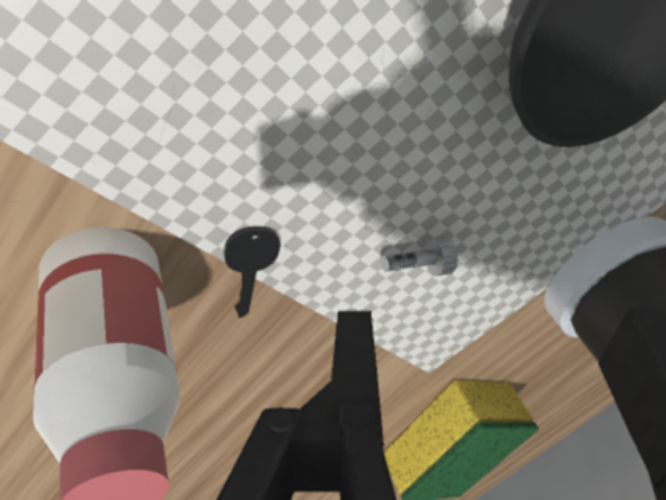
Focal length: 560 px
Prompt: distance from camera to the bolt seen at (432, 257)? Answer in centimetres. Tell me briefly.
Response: 27.3 centimetres from the camera.

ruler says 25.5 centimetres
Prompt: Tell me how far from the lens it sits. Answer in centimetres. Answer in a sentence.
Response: That's 25.5 centimetres.

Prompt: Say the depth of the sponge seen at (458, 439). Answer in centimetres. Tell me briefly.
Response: 35.9 centimetres from the camera.

